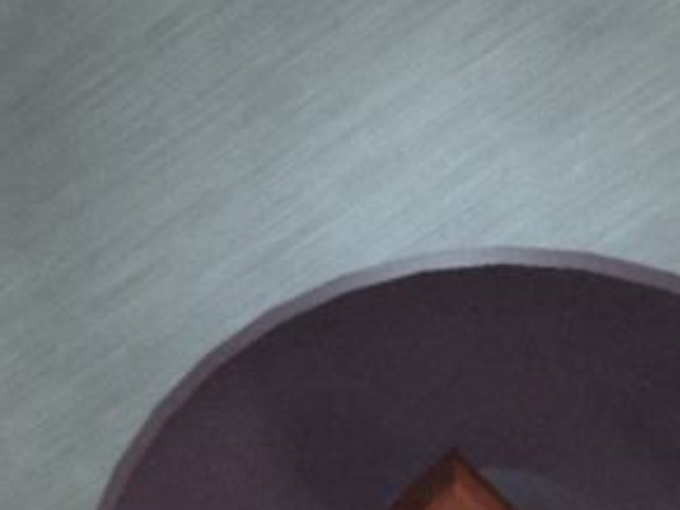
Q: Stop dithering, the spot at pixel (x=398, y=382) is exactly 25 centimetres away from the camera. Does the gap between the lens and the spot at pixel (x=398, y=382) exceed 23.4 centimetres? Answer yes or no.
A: Yes
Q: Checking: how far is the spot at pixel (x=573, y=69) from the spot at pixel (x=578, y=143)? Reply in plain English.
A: As the crow flies, the spot at pixel (x=573, y=69) to the spot at pixel (x=578, y=143) is 1.7 centimetres.
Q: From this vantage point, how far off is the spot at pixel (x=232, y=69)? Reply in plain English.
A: Seen from the camera, the spot at pixel (x=232, y=69) lies at a depth of 26.4 centimetres.
